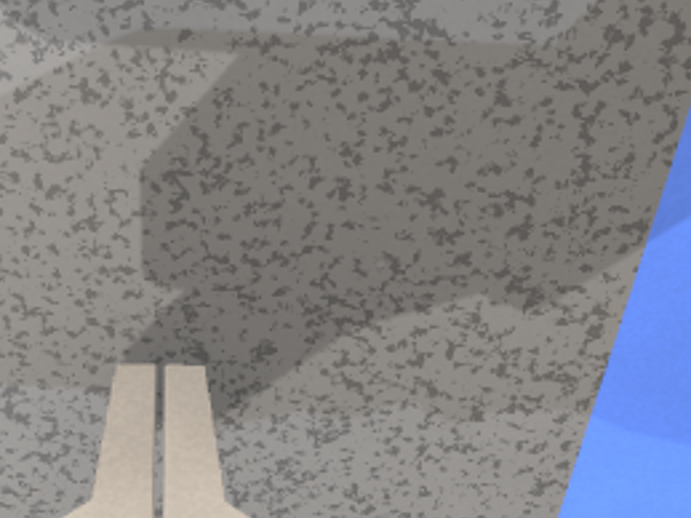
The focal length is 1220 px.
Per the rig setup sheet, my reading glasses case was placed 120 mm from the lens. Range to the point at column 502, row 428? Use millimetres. 164 mm
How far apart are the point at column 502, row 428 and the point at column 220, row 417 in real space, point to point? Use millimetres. 37 mm
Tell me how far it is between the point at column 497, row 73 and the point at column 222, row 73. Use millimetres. 28 mm
